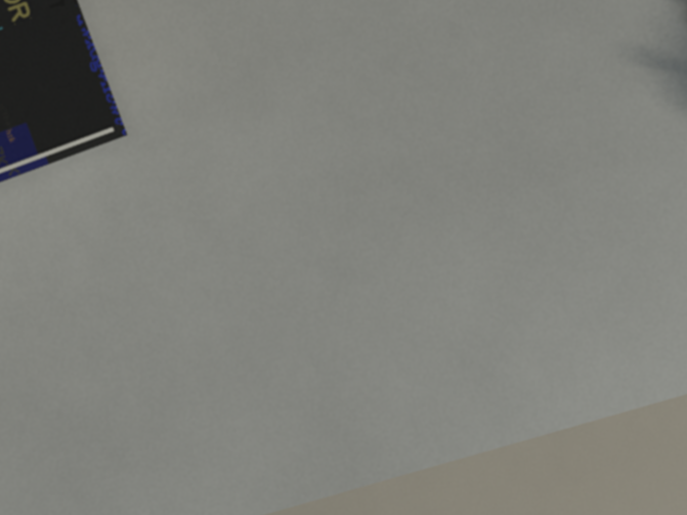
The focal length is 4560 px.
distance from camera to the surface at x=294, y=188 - 81.1 centimeters.
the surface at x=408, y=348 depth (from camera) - 81.1 centimeters.
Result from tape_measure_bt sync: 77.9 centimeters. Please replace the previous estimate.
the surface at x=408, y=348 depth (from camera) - 77.9 centimeters.
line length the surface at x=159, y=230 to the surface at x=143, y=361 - 2.3 centimeters.
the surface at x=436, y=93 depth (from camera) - 78 centimeters.
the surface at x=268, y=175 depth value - 77.9 centimeters.
